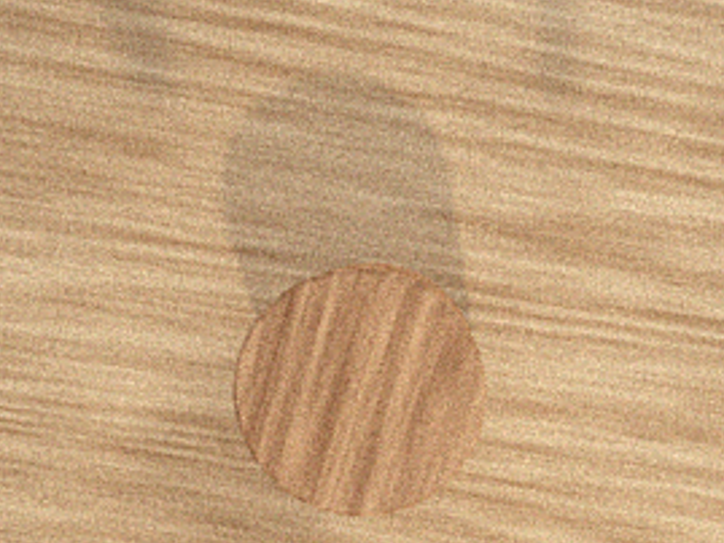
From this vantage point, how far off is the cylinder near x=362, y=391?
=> Around 6.2 in.
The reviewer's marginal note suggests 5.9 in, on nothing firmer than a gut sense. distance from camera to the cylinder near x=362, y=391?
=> Around 6.2 in.
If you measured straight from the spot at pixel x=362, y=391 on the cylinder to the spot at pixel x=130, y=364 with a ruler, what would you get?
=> Around 3.1 in.
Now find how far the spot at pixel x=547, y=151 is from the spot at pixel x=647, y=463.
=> Around 3.5 in.
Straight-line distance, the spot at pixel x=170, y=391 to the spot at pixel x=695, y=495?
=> Around 5.9 in.
